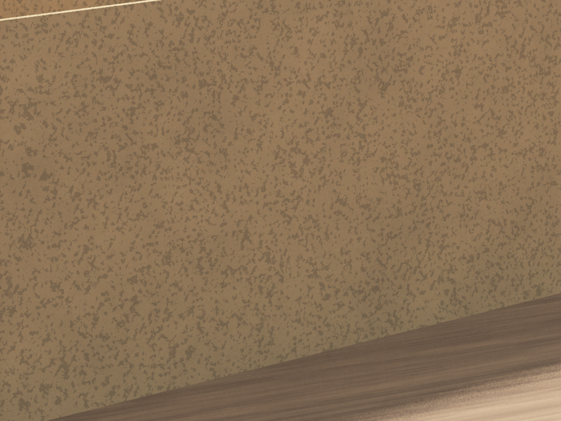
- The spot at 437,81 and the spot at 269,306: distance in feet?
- ~0.6 feet
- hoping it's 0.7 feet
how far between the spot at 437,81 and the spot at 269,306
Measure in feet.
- ~0.6 feet
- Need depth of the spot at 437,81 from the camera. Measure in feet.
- ~4.9 feet
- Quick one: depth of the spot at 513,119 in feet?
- ~5 feet
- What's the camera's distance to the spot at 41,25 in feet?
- ~4.2 feet
